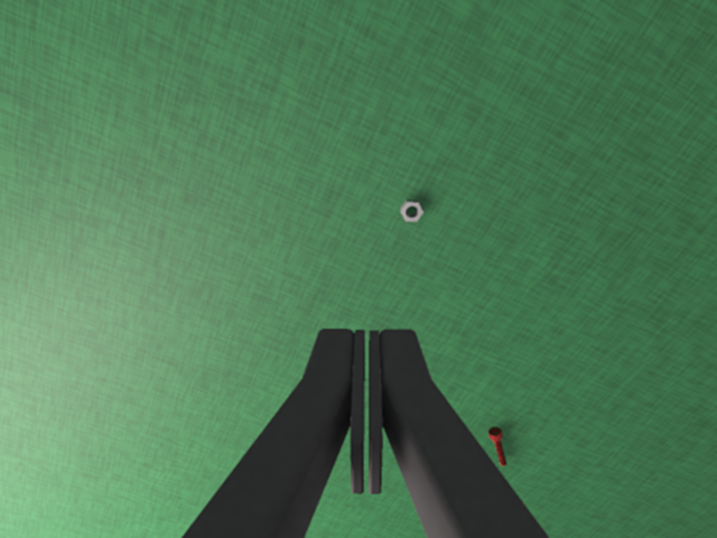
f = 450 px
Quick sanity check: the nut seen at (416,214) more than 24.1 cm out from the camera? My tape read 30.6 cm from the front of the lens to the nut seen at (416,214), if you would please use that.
yes
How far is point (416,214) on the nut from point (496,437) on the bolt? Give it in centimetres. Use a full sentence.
The Euclidean distance from point (416,214) on the nut to point (496,437) on the bolt measures 21.4 cm.
